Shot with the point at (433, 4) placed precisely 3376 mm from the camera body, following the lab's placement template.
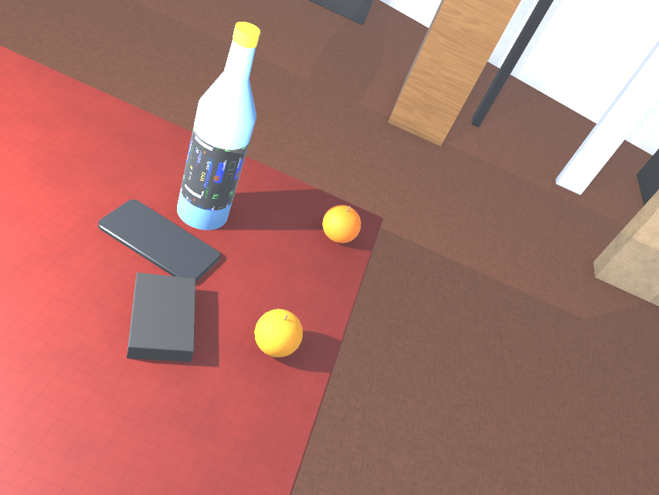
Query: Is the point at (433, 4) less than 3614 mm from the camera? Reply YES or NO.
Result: YES.
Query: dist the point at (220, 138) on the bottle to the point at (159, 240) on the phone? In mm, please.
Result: Approx. 157 mm.
